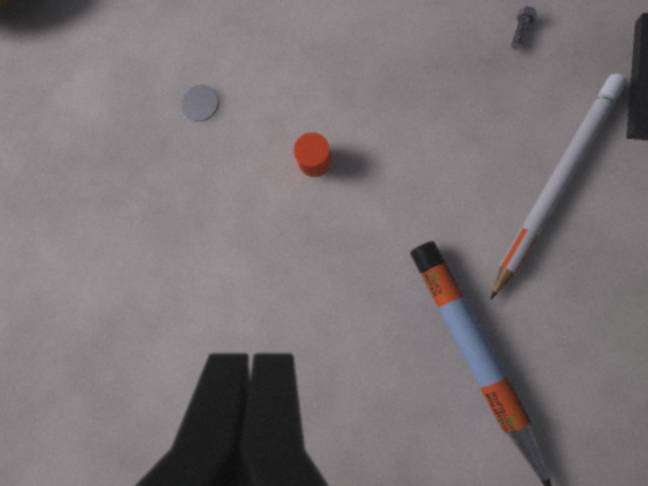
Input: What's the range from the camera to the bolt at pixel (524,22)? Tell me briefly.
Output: About 29.8 cm from the camera.
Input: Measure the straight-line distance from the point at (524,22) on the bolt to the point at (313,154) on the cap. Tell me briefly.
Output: Looks like 14.6 cm.
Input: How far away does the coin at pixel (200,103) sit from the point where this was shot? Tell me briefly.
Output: 31.5 cm or so.
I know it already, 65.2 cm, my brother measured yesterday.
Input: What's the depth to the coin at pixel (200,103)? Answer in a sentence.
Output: The depth is 65.2 cm.
